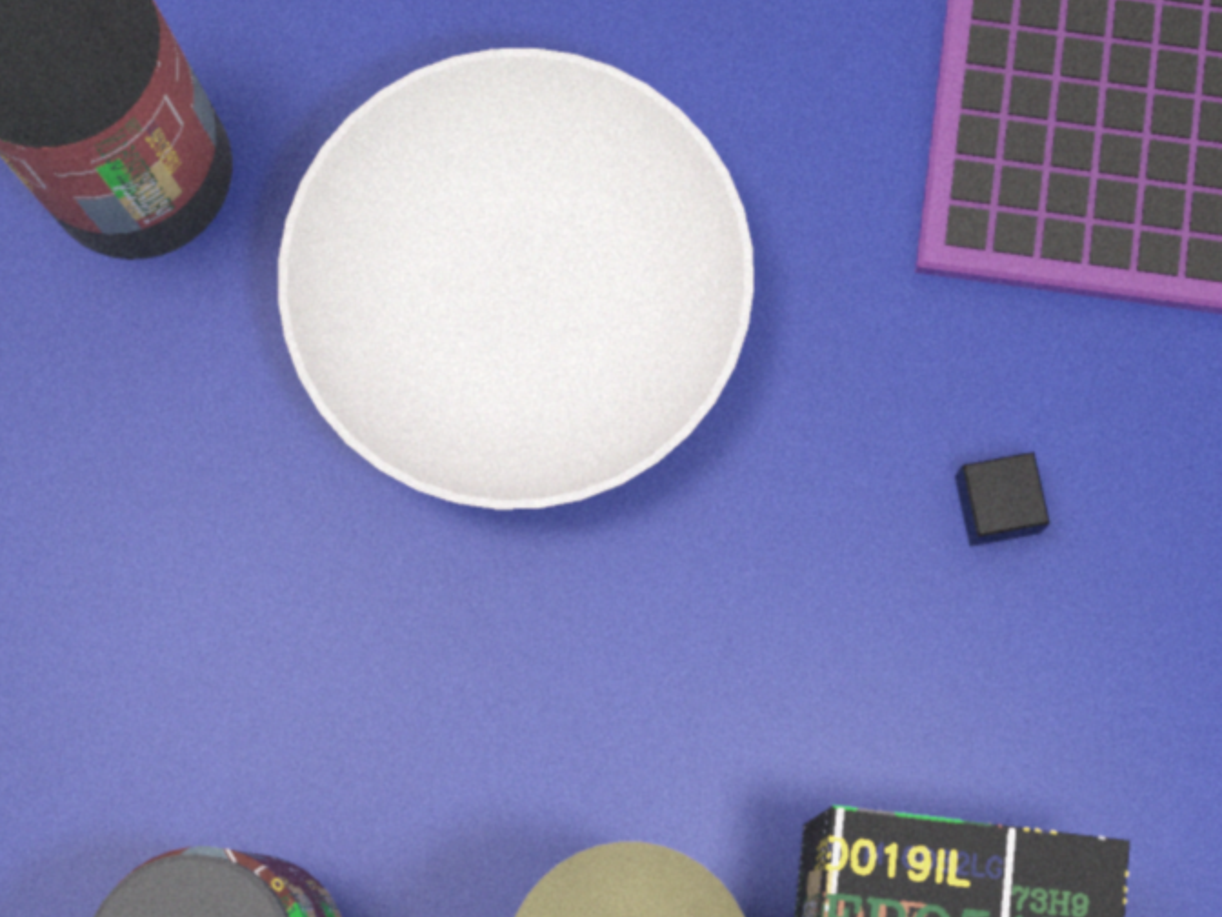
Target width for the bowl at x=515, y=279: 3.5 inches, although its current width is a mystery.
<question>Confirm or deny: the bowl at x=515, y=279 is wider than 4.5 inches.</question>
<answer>Yes</answer>
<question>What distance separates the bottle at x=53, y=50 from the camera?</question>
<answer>About 31.5 inches</answer>
